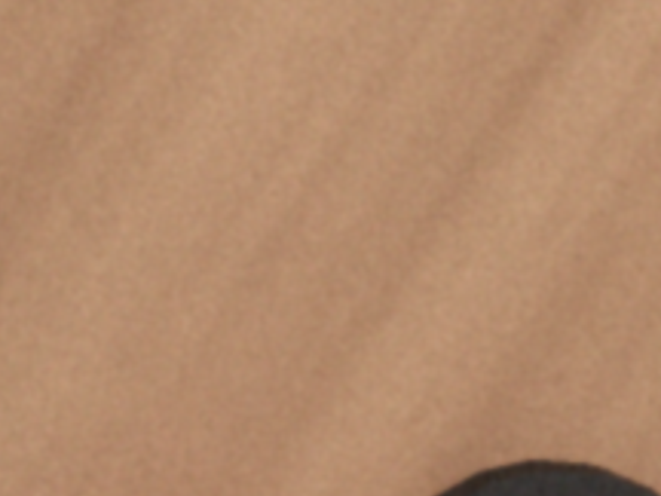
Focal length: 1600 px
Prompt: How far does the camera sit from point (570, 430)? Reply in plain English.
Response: Roughly 11.8cm.

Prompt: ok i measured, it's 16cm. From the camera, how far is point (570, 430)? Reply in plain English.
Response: The depth is 16cm.

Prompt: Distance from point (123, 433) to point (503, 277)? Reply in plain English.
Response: It comes to 3.9cm.

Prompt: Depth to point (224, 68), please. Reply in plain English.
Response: Depth: 14.9cm.

